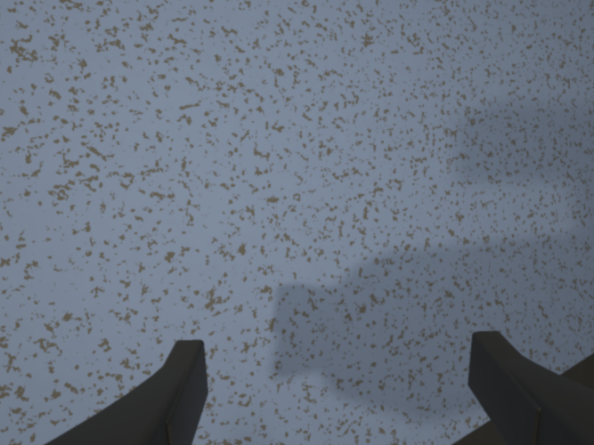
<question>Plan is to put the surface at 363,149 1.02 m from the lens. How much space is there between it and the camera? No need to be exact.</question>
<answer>Approximately 0.18 m.</answer>
